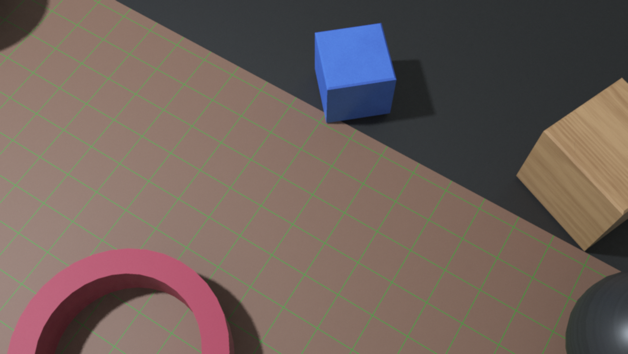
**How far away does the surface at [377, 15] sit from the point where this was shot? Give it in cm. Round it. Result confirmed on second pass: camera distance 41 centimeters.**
41

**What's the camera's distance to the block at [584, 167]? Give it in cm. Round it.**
31

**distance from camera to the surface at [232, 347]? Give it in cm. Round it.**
32

